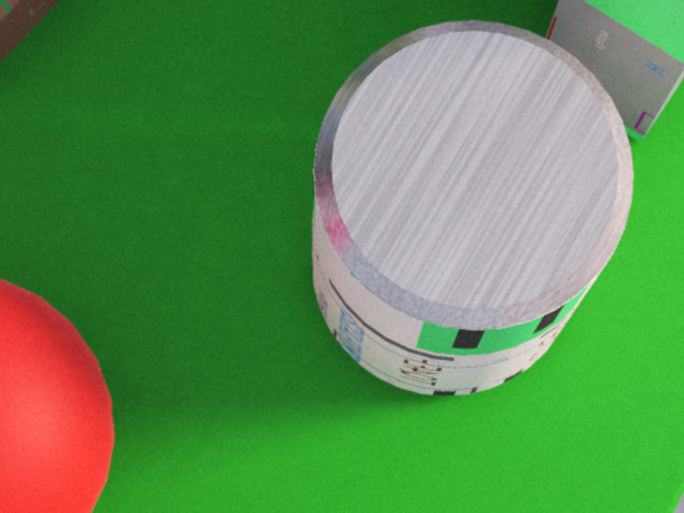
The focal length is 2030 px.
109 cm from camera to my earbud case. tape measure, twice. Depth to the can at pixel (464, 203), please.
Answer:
46 cm.
